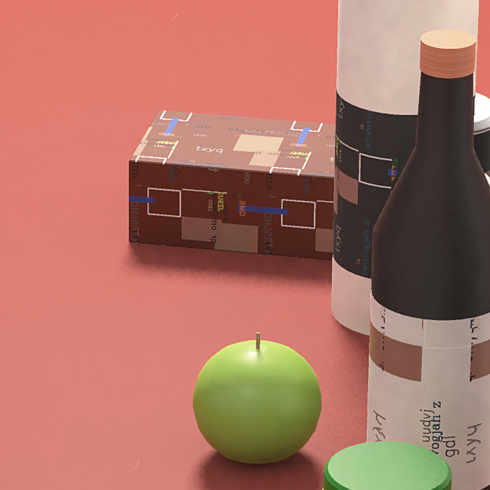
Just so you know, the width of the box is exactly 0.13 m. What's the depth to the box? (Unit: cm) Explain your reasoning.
Real size = 13.0 cm (your figure)
Edge pixels: (129, 175), (333, 192)
Size in the image = √((333 − 129)² + (192 − 175)²) = 205 px
Focal length ≈ 3570 px
Depth = focal length × real size / size in the image = 3570 × 13.0 / 205 = 226.4 cm
